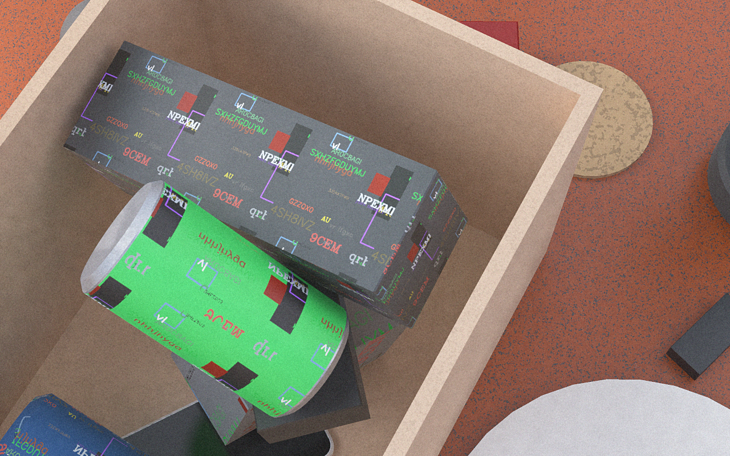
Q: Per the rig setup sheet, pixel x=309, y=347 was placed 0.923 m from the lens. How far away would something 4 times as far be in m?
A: Going by the figure you gave, it's 3.692 m.
